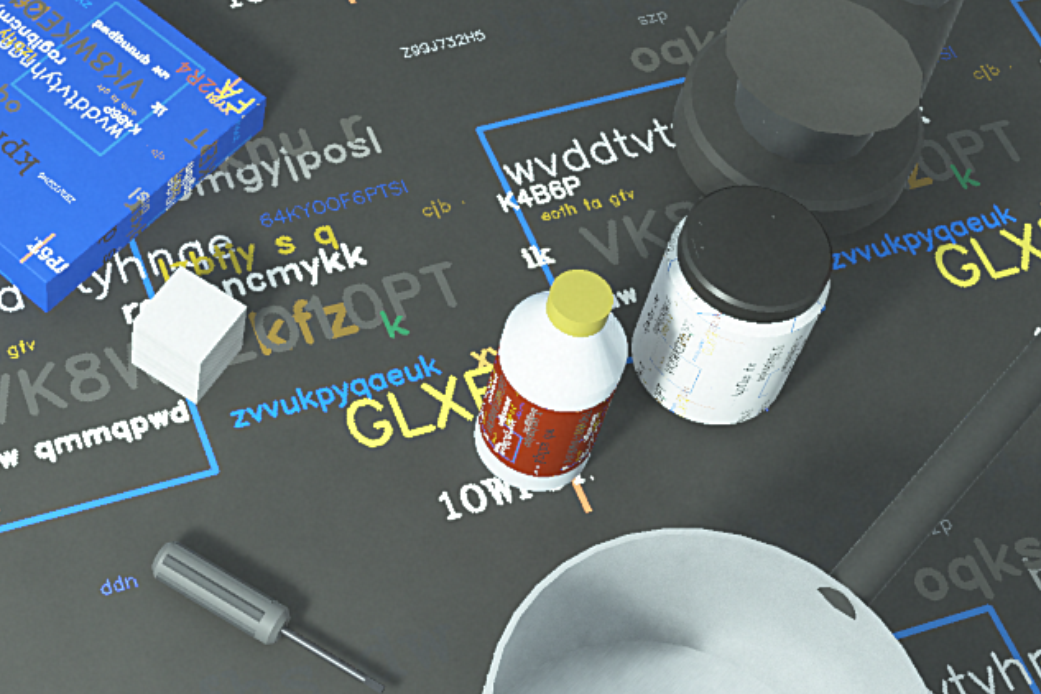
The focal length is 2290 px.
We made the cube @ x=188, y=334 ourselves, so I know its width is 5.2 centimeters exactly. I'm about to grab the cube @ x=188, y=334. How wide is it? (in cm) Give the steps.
Actual size ≈ 5.2 cm (your figure)
No estimate is needed, so the answer is 5.2 cm.
